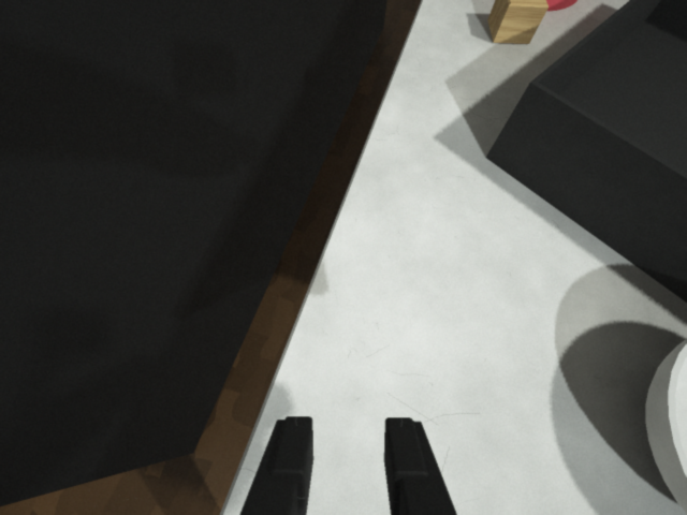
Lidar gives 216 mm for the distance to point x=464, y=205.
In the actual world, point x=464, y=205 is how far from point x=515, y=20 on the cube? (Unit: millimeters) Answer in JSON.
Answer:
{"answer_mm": 171}
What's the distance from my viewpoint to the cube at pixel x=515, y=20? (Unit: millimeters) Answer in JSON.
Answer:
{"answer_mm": 267}
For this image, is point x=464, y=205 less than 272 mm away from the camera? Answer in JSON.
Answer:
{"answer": true}
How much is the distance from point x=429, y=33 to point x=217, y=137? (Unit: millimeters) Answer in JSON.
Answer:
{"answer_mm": 322}
